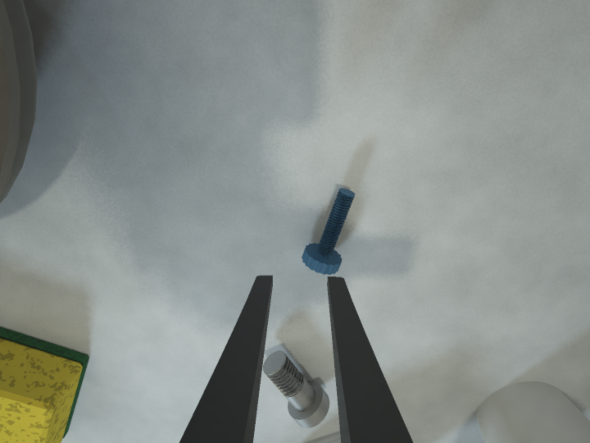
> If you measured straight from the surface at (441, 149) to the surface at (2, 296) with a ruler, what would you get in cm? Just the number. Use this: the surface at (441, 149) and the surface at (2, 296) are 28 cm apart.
28
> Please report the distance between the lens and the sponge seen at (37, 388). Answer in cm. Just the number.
19.9
